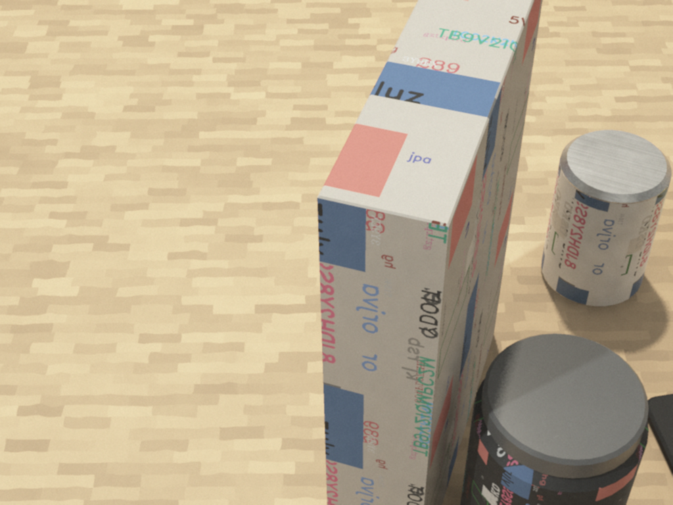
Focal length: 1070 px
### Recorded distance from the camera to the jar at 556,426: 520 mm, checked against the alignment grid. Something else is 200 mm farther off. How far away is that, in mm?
720 mm

